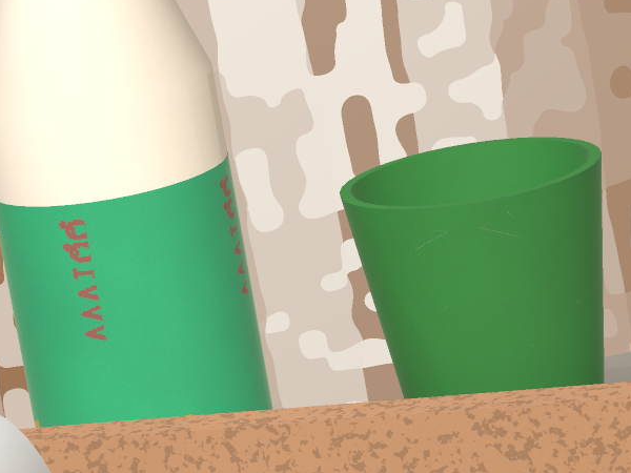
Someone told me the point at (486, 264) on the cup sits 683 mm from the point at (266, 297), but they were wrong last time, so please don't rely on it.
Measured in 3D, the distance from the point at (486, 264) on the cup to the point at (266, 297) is 396 mm.
